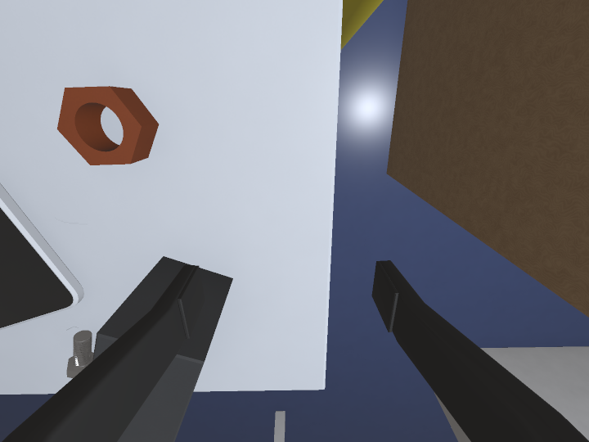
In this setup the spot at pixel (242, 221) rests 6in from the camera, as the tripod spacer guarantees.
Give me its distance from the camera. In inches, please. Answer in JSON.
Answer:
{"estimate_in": 6}
